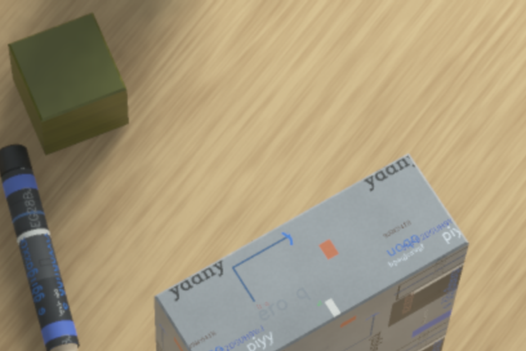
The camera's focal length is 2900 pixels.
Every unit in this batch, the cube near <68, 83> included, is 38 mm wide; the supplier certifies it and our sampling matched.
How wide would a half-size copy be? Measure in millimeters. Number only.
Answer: 19
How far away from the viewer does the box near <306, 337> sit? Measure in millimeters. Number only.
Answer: 927
